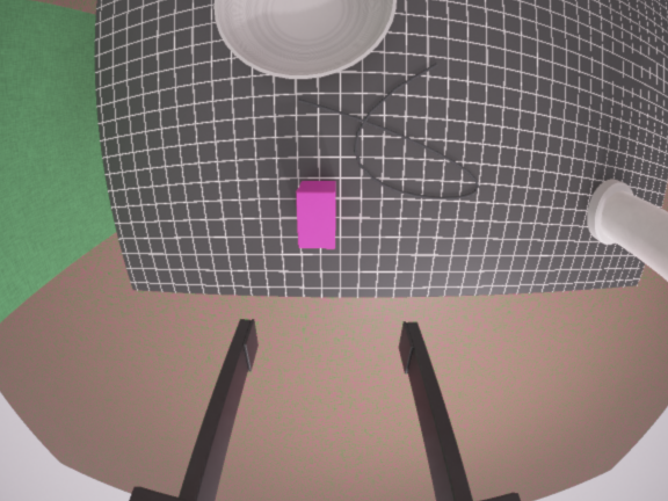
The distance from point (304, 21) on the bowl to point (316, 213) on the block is 19.5 cm.
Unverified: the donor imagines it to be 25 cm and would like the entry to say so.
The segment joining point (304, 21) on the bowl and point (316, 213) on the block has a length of 19.5 cm.
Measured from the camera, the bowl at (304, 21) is 25.4 cm away.
